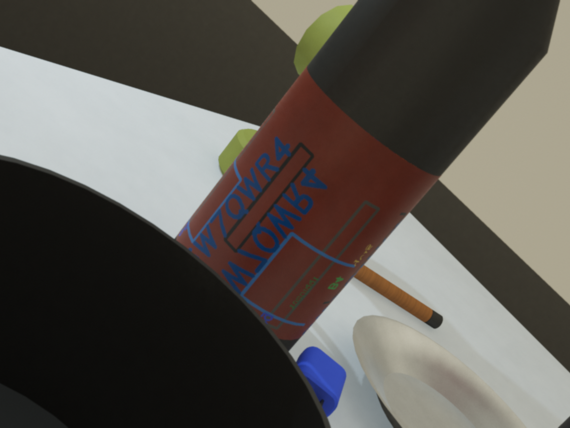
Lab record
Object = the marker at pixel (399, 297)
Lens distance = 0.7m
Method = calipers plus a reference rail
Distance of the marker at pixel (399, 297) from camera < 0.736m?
yes
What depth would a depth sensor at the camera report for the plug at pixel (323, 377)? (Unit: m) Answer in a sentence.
The camera sees the plug at pixel (323, 377) at a depth of 0.476m.
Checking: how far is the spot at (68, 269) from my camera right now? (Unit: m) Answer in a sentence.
The range from the camera to the spot at (68, 269) is 0.313m.
